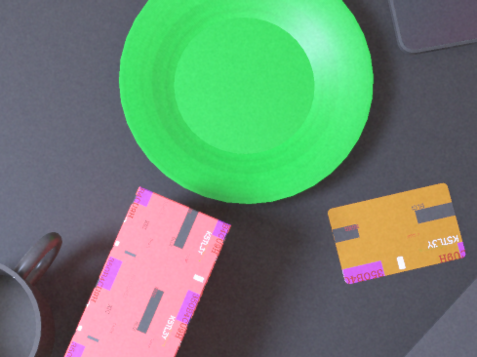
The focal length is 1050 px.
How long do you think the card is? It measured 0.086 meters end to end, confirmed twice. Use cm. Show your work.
Physical size = 8.6 cm (from the question)
So the length is 8.6 cm.
